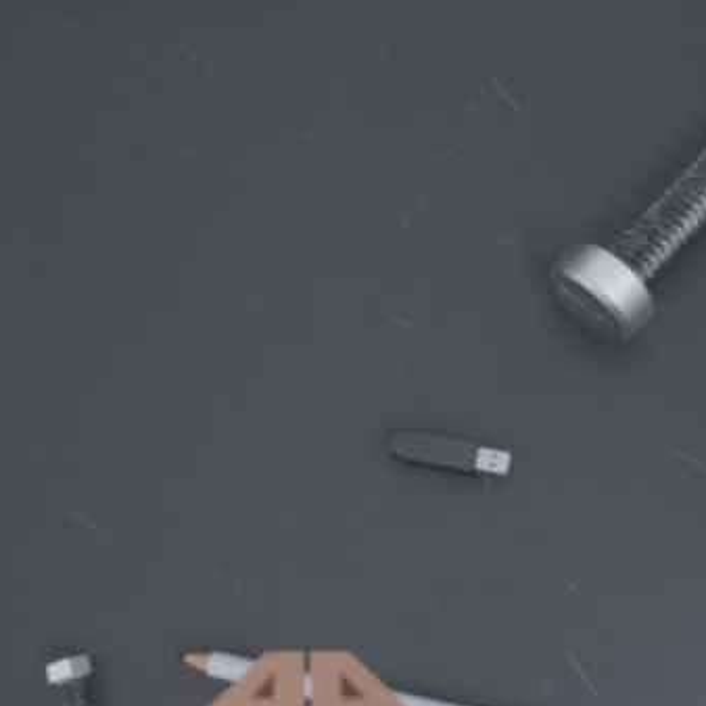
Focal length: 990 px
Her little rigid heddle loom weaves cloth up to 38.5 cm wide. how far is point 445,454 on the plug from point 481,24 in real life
I'd say 19.3 cm.
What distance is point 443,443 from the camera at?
I'd say 37.1 cm.
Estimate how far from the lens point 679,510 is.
It's 36.3 cm away.
